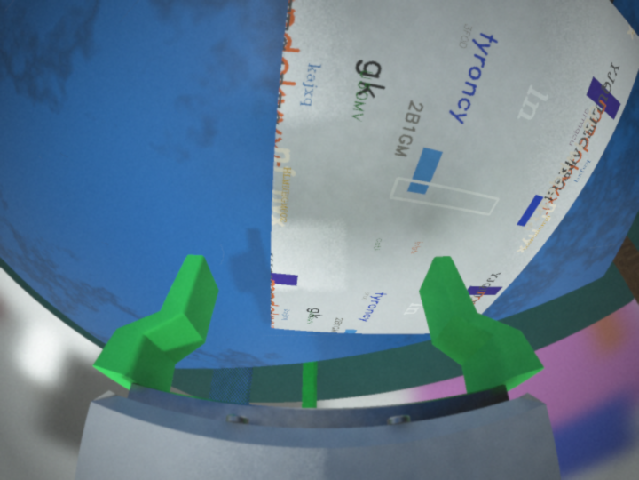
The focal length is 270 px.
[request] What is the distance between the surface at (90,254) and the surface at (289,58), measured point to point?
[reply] 9.3 in.
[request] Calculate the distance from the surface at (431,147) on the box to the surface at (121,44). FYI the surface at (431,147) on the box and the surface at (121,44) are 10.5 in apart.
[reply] 10.5 in.
